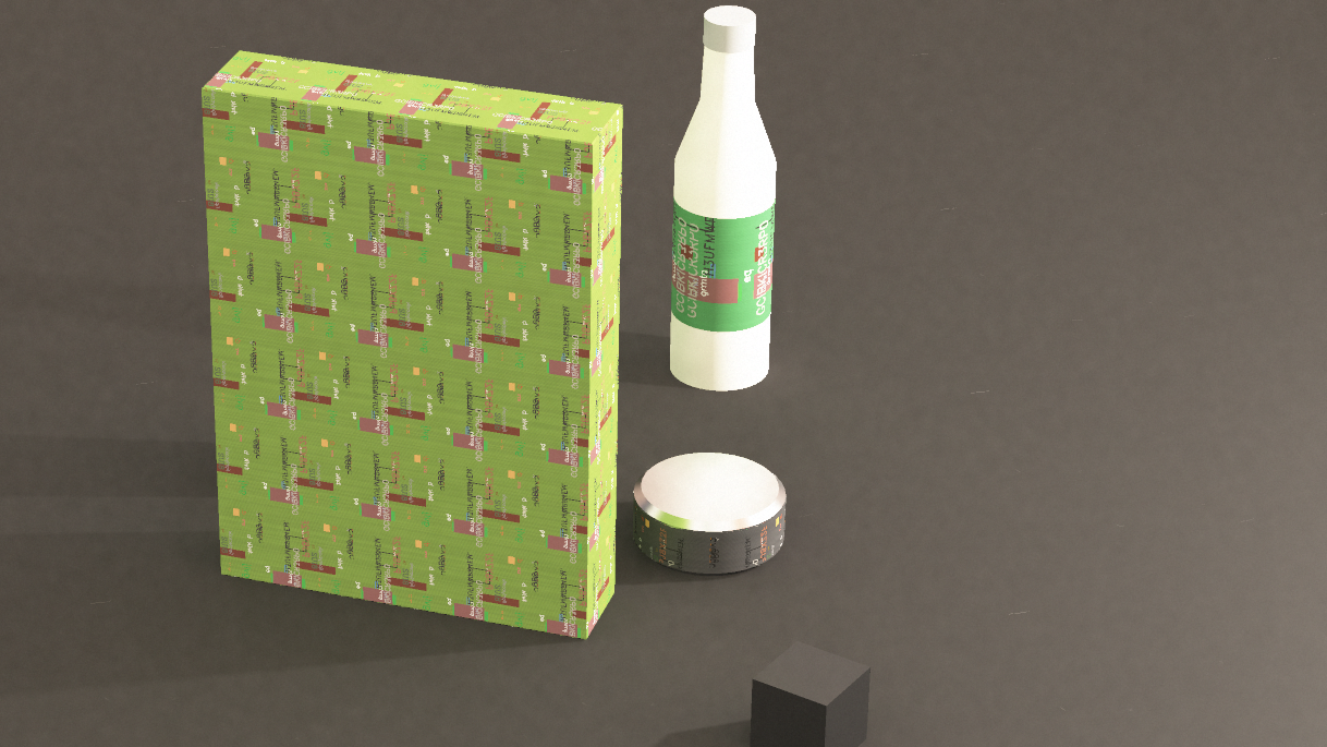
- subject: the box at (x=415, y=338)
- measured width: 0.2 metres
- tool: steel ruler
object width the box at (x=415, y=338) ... 0.2 metres.
